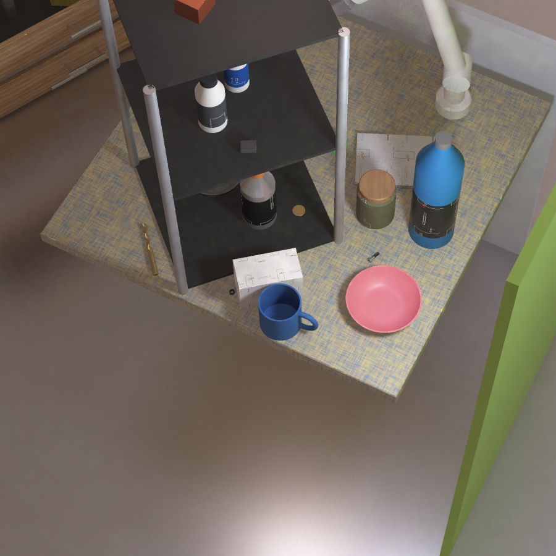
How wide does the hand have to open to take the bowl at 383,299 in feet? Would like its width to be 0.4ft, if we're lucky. 0.5
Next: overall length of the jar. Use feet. 0.4
